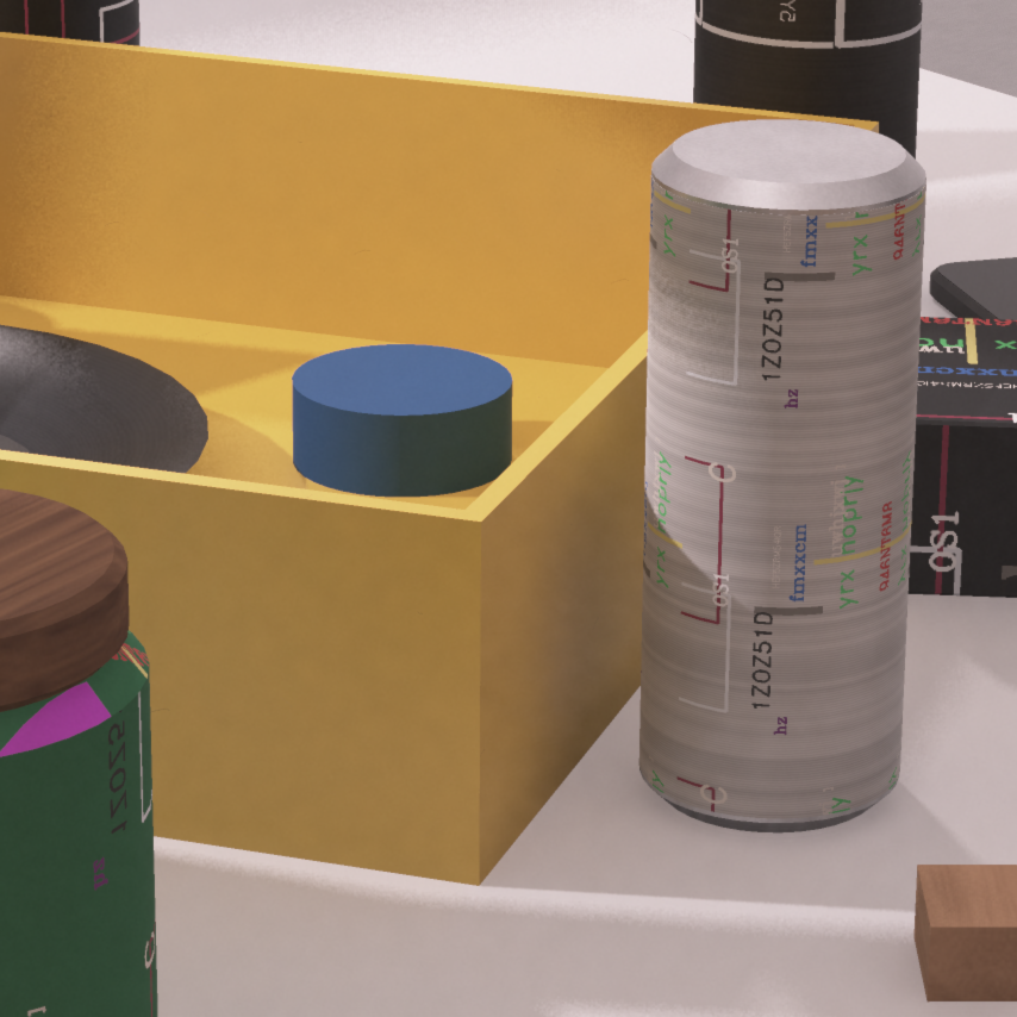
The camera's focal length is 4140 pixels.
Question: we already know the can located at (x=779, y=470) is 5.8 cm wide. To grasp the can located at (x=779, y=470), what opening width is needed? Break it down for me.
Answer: Physical size: about 5.8 cm, as given
No estimate is needed, so the answer is 5.8 cm.
